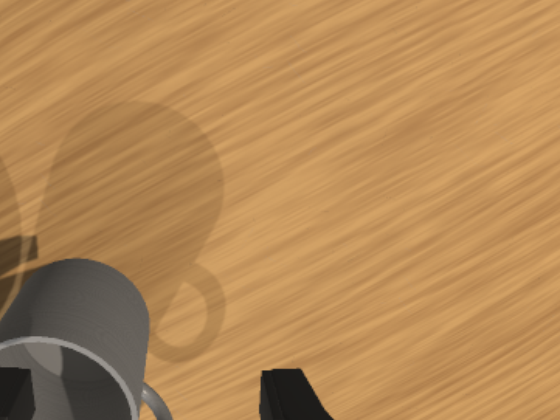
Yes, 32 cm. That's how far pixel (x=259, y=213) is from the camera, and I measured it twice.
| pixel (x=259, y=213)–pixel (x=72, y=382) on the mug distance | 14.5 cm. |
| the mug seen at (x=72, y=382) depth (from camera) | 32.4 cm. |
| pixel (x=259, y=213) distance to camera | 32 cm. |
